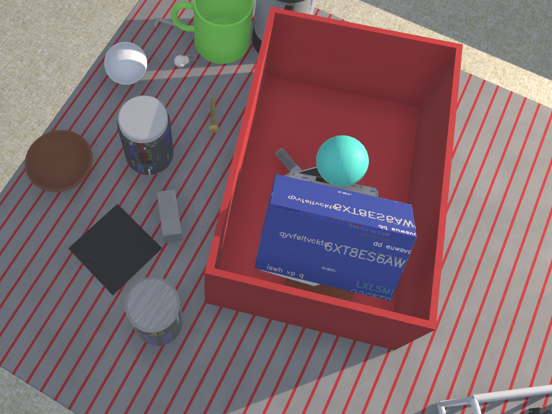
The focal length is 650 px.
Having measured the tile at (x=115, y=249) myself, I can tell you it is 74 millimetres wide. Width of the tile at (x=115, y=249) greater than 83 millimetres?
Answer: No
